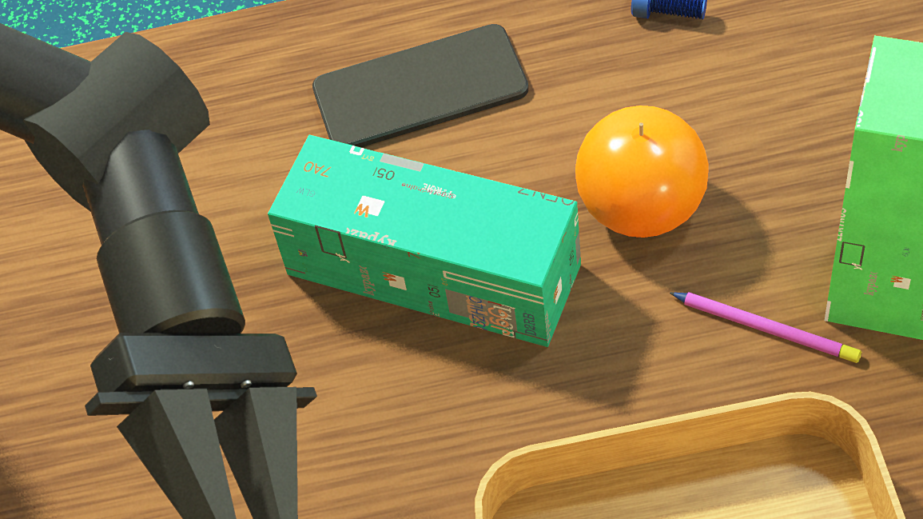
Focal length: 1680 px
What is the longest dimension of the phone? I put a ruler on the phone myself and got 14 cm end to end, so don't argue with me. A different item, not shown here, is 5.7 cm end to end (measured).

14 cm.

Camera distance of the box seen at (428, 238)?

100.6 cm.

